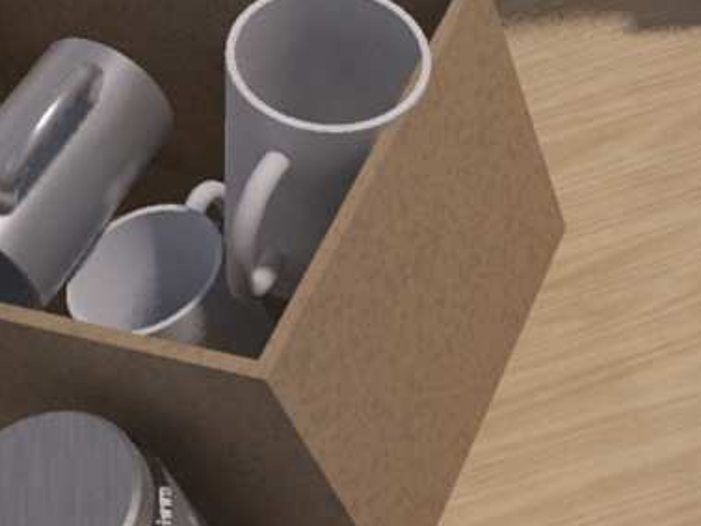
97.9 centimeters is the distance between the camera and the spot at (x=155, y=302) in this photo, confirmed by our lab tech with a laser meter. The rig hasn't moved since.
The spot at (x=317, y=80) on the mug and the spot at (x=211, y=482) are 22.5 centimeters apart.
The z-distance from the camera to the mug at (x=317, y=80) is 86.8 centimeters.
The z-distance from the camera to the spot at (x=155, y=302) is 97.9 centimeters.
